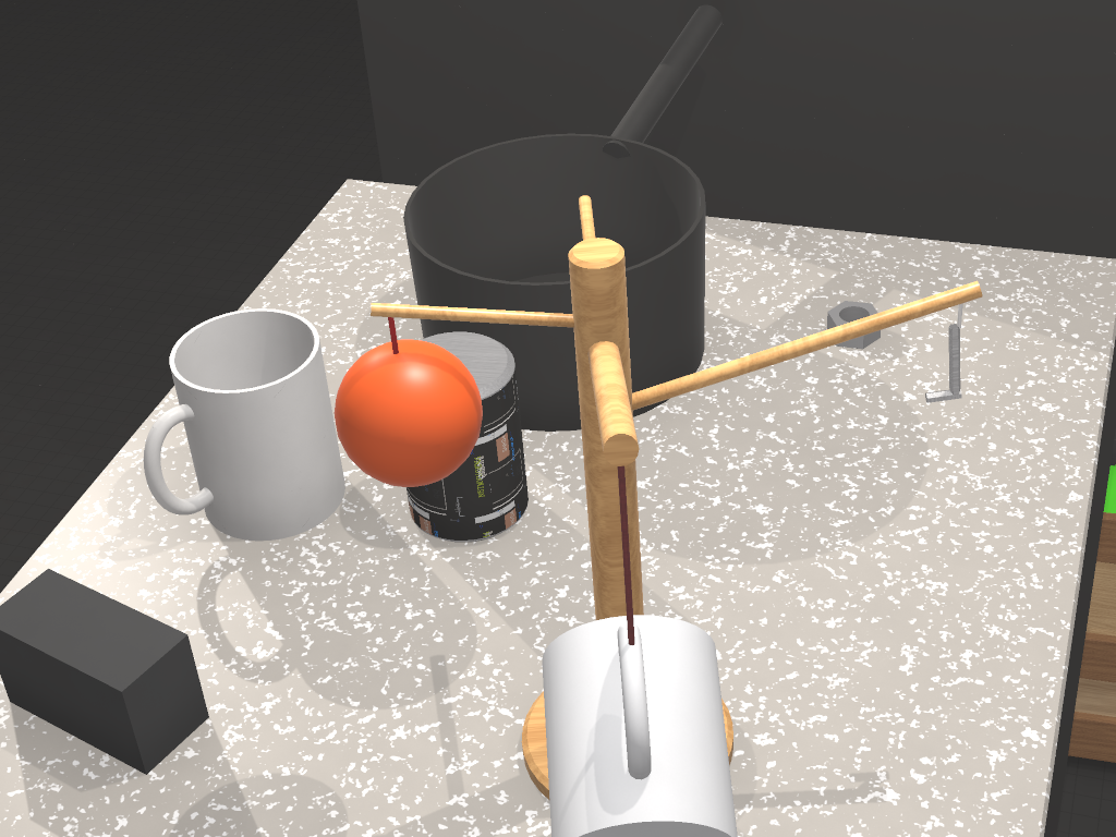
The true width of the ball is 7 centimeters.
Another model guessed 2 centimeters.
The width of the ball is 7 centimeters.
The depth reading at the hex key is 81 centimeters.
